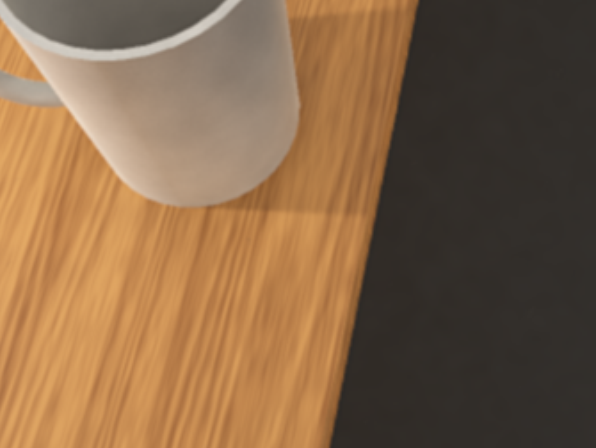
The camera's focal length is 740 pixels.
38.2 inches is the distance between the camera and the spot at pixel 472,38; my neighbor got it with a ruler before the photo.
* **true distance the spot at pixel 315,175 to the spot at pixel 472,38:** 31.4 inches
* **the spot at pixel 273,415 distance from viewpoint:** 8.5 inches
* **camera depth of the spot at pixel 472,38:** 38.2 inches
